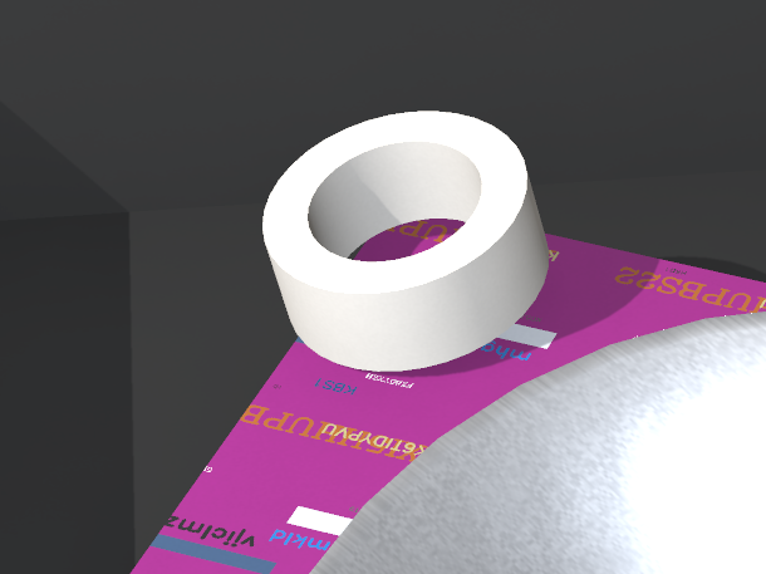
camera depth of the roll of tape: 93.3 cm.
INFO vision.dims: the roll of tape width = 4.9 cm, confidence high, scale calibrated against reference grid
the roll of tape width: 4.9 cm.
